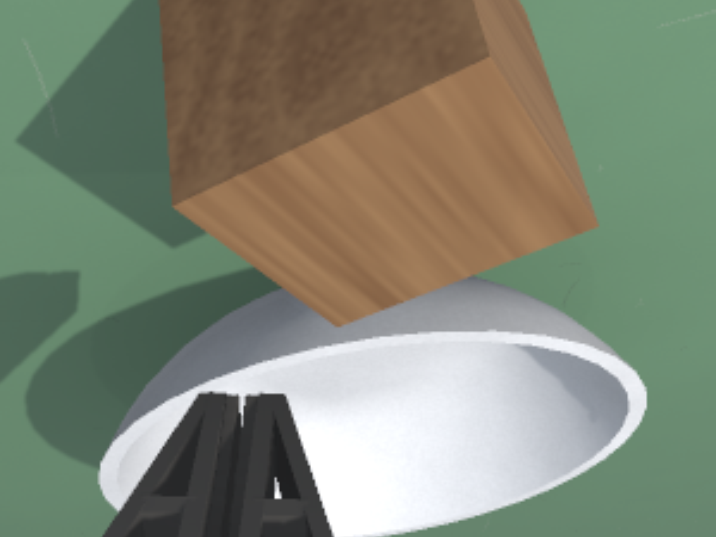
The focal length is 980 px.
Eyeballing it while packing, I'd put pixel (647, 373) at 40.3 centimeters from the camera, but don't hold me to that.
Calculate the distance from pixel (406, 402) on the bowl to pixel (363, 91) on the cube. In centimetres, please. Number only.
12.9
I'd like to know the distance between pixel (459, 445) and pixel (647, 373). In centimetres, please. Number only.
5
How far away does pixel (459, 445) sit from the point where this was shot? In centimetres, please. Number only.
20.8
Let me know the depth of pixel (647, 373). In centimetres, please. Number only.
22.6
